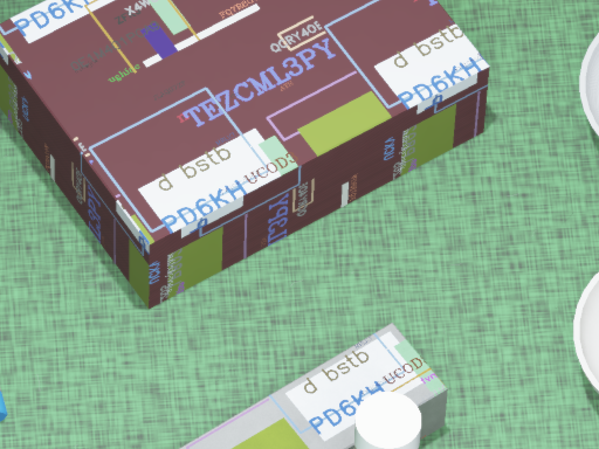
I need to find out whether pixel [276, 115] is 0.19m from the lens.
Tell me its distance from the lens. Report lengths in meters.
~2.83m
